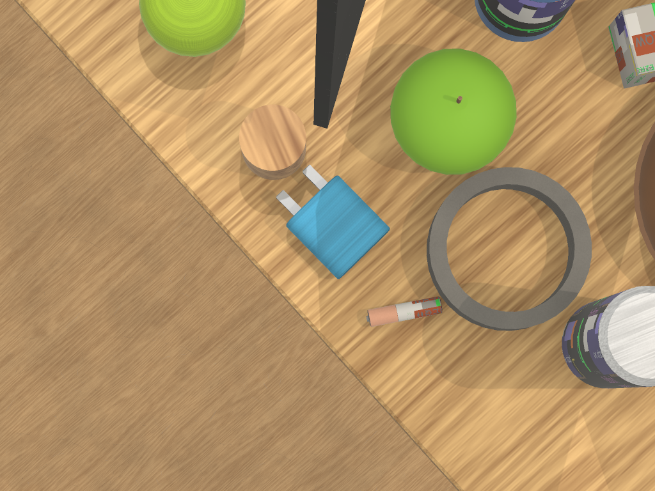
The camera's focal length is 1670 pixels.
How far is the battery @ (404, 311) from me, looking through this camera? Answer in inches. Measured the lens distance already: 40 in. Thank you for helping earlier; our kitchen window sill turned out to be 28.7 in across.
40 in
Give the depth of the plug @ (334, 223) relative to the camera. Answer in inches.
39.7 in
